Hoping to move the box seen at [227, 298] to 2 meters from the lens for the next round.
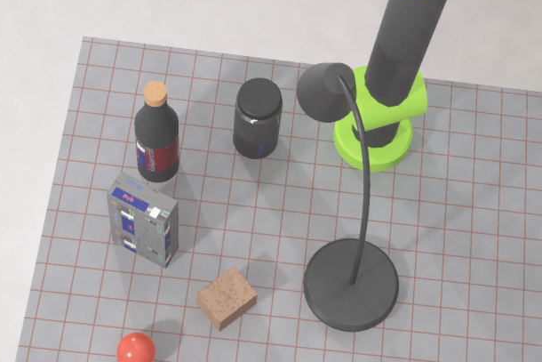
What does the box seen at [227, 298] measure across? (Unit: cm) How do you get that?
Depth ~ 184.7 cm
Opposite edges: (205, 314), (247, 282)
Span in pixels = sqrt((247 - 205)**2 + (314 - 282)**2) = 53 px
Focal length ~ 1360 px
Real span = depth * span in pixels / focal length = 184.7 * 53 / 1360 = 7.2 cm
